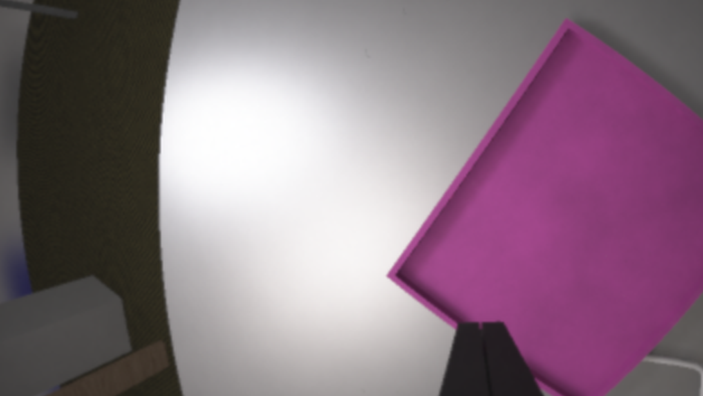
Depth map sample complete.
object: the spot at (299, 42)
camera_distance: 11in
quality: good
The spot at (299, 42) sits 11in from the camera.
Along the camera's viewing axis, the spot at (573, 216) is 8in out.
